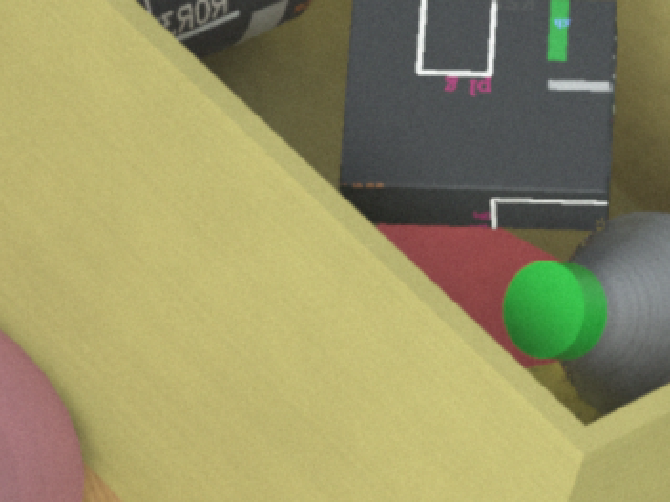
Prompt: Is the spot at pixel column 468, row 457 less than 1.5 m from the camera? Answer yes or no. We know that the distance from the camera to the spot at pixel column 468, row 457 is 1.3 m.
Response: yes

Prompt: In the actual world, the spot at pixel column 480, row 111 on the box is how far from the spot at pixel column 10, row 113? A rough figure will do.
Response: 0.1 m

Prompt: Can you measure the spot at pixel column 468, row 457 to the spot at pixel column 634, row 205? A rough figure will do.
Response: 0.2 m

